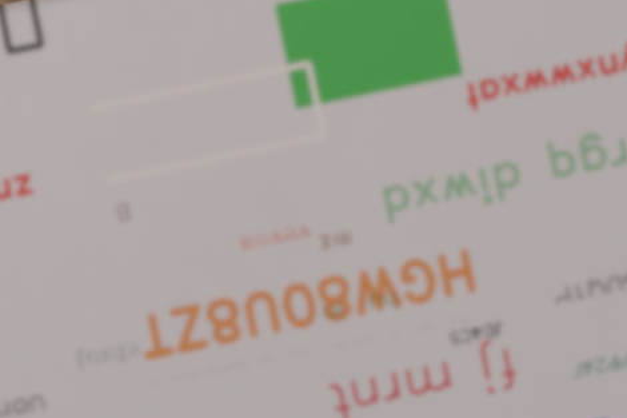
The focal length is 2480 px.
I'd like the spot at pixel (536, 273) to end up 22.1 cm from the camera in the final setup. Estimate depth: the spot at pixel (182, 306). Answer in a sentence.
It's about 21.8 cm away.
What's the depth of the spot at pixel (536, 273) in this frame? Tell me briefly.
Roughly 22 cm from the viewpoint.
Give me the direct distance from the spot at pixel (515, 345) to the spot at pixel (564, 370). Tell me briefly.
Looks like 0.5 cm.
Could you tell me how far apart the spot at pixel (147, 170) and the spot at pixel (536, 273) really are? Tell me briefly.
roughly 3.5 cm
